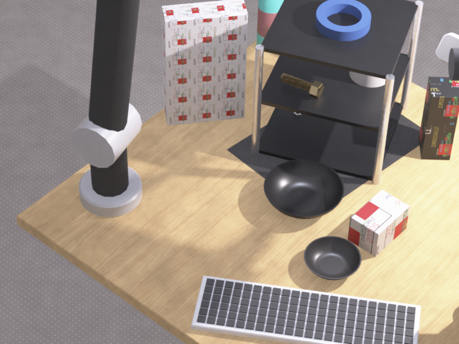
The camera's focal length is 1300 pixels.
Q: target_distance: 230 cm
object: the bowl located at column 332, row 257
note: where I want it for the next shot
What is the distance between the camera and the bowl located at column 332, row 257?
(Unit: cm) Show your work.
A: Actual span ≈ 11.6 cm
Endpoints: (303, 258), (361, 258)
Span in the image = 361 − 303 = 58 px
Distance = focal length × actual span / span in the image = 1300 × 11.6 / 58 = 260.0 cm
